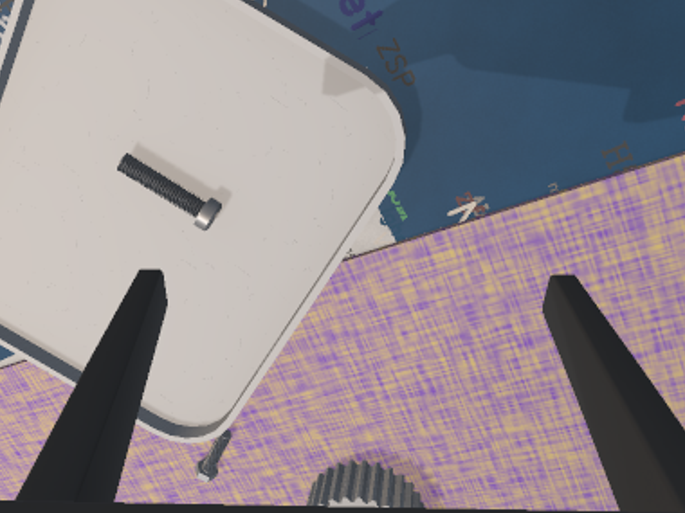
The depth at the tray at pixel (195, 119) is 233 millimeters.
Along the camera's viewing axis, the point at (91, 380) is 127 millimeters out.
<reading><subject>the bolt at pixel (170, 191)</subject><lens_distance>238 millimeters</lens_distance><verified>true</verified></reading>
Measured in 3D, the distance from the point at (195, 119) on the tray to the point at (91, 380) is 130 millimeters.
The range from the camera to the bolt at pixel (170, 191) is 238 millimeters.
